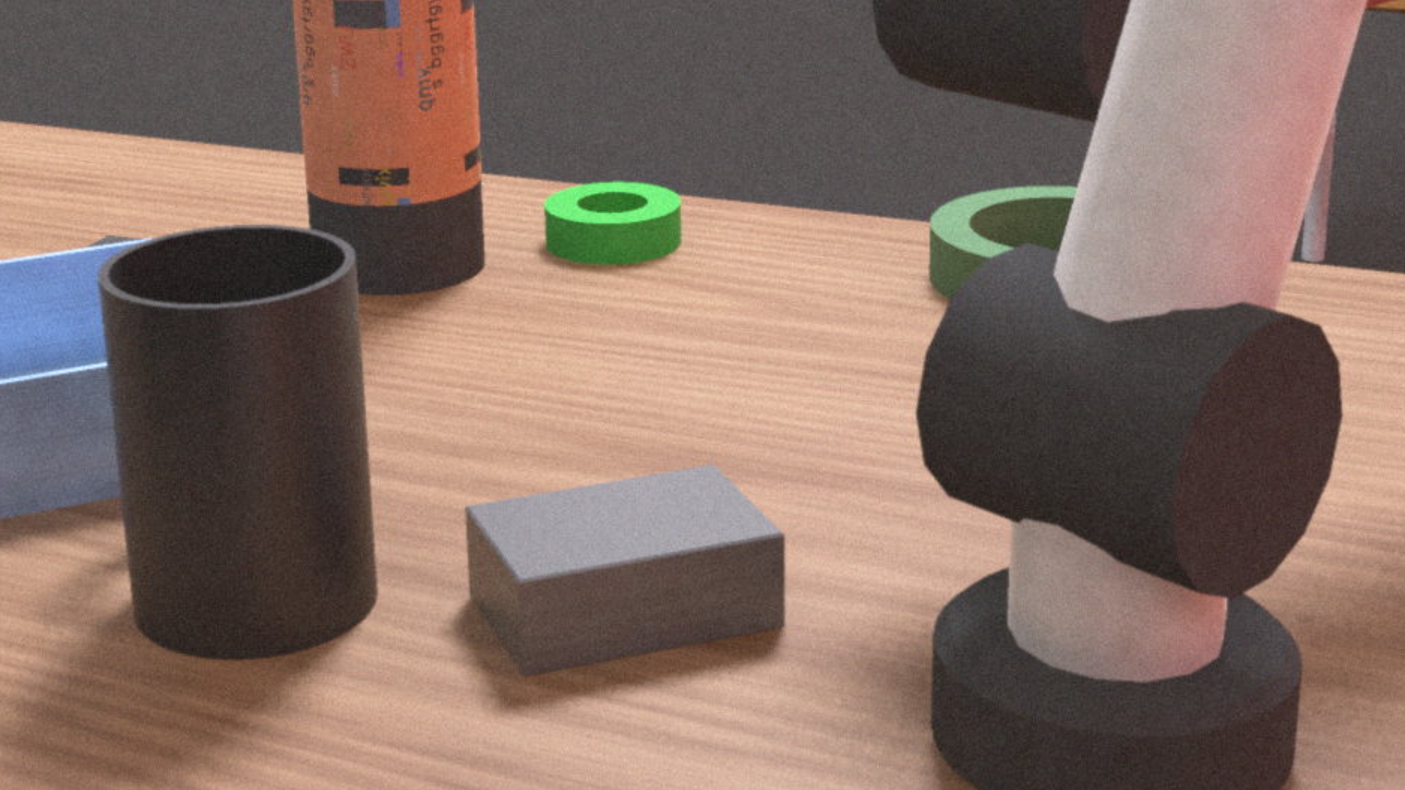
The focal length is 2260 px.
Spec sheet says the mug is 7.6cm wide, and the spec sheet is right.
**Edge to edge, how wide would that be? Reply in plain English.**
That's given as 7.6cm.

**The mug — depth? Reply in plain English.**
The camera is 67.5cm from the mug.

